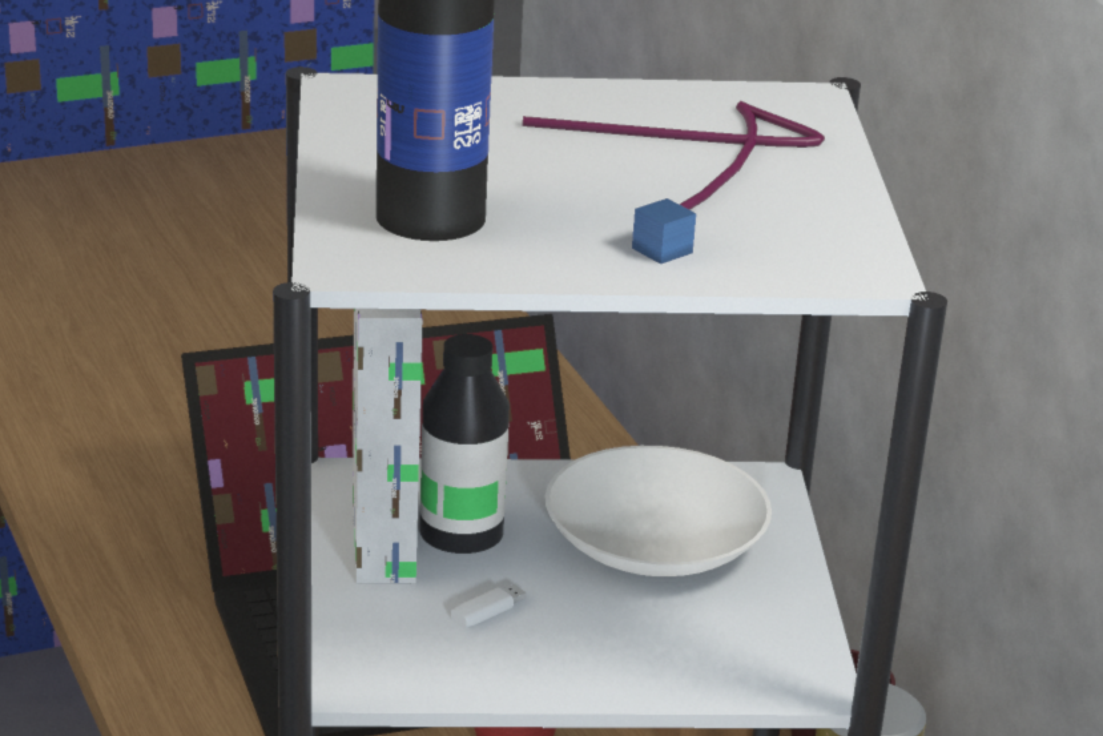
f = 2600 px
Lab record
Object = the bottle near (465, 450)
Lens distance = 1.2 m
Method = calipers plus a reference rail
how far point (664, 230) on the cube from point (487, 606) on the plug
roughly 0.22 m
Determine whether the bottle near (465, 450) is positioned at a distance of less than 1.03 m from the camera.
no
